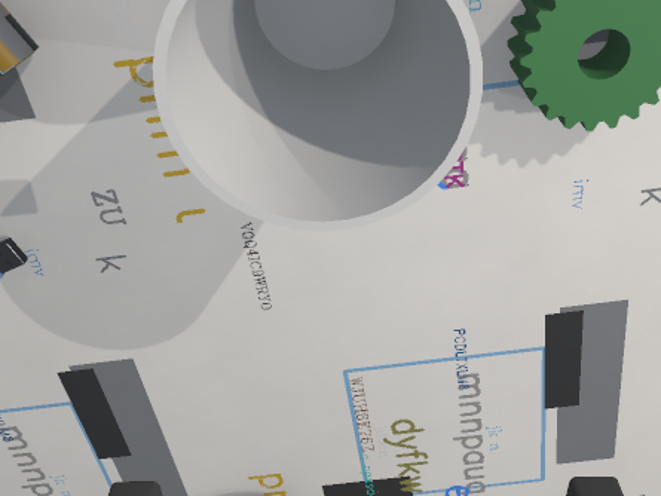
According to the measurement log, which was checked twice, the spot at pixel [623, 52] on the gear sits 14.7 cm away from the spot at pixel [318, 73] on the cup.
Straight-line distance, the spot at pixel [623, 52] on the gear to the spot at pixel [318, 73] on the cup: 14.7 cm.
